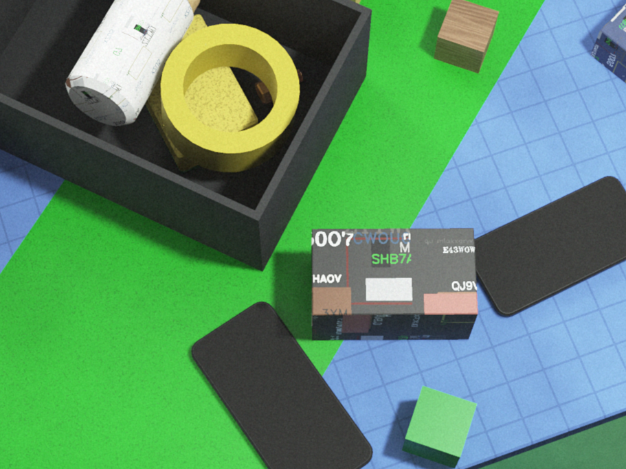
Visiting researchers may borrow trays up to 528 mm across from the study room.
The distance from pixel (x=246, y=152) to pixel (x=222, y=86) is 90 mm.
